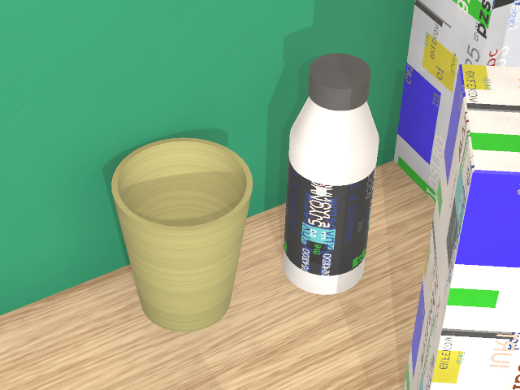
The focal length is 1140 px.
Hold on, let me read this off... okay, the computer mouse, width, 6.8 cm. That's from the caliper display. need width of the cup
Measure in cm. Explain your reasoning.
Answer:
Depth ≈ 57.0 cm
Edge pixels: (127, 248), (246, 218)
Span in pixels = √((246 - 127)² + (248 - 218)²) = 123 px
True span = depth · span in pixels / focal length = 57.0 · 123 / 1140 = 6.2 cm
